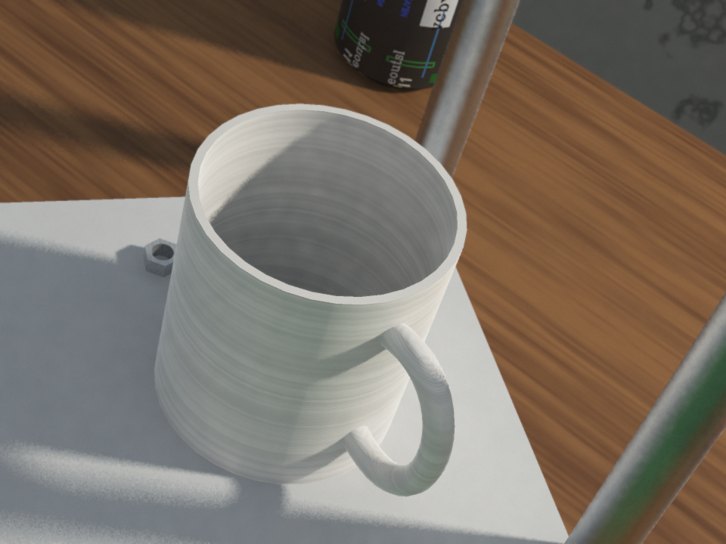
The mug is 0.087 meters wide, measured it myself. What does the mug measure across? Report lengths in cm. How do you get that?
Real size ≈ 8.7 cm (your figure)
Answer: 8.7 cm
